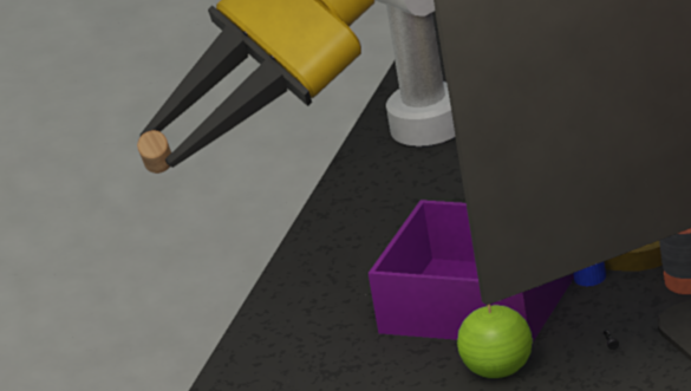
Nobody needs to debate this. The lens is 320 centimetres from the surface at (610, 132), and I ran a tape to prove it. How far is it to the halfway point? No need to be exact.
160 centimetres
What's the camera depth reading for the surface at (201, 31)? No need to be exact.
about 601 centimetres
